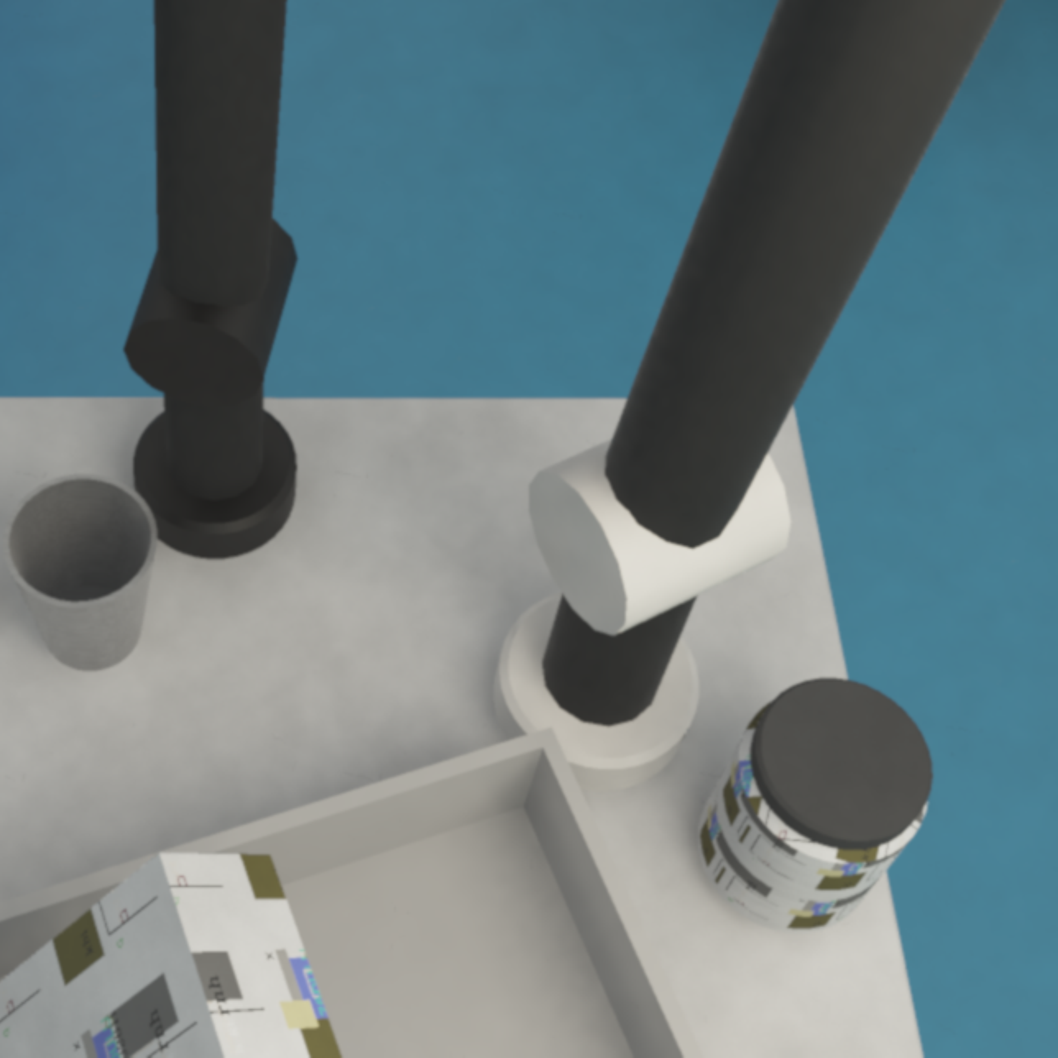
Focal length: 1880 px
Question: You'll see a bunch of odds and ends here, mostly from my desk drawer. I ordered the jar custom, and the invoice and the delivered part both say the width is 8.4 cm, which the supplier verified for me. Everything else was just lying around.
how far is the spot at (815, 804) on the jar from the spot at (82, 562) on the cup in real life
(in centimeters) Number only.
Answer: 40.4

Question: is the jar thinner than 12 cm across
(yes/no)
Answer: yes

